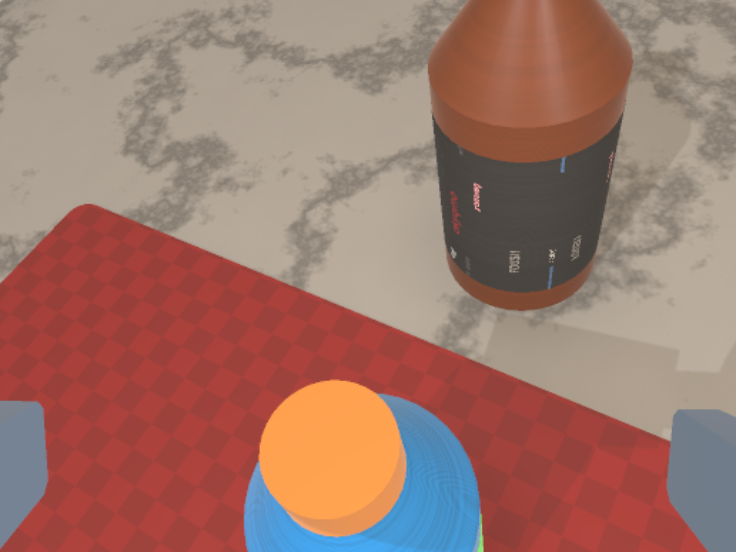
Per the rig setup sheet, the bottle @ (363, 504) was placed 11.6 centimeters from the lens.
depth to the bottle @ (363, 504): 11.6 centimeters
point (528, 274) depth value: 24.2 centimeters
